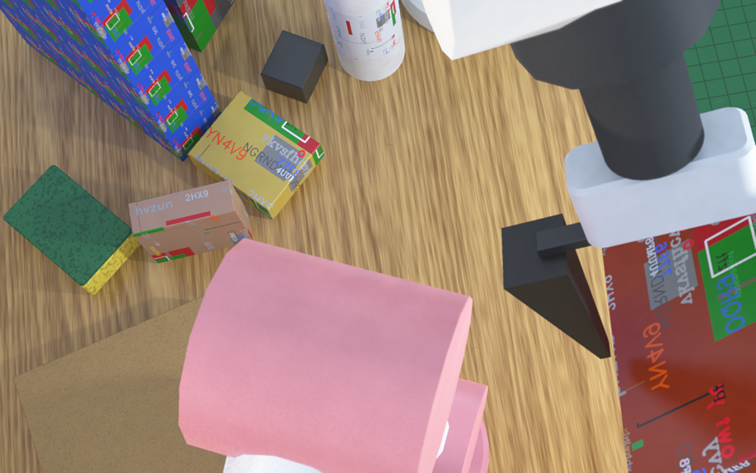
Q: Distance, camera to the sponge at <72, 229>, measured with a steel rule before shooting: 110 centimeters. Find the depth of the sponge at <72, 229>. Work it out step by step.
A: Depth = 110.0 cm (as stated)
So the depth is 110.0 cm.
